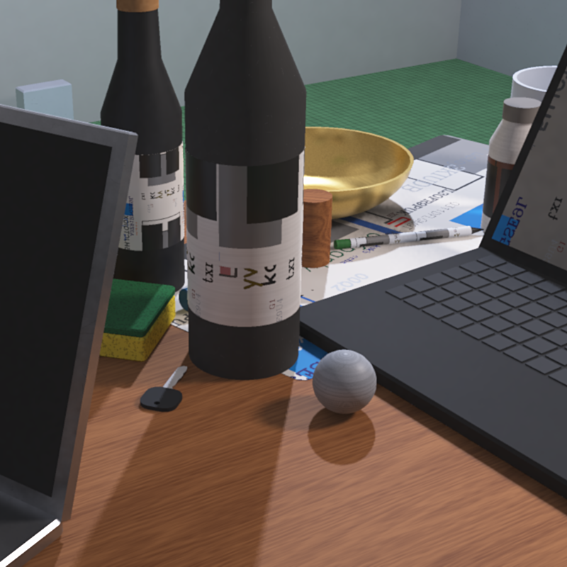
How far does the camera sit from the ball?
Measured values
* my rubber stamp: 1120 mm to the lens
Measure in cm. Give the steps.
True span ~ 3.8 cm
Opposite edges: (312, 382), (375, 382)
Apparent span = 375 - 312 = 63 px
Focal length ~ 1160 px
Distance from the camera = focal length * true span / apparent span = 1160 * 3.8 / 63 = 70.0 cm
